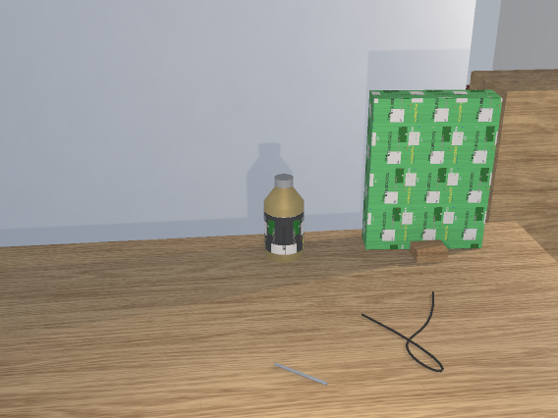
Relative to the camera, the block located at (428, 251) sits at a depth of 42in.
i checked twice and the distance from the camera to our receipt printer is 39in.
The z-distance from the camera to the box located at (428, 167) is 42in.
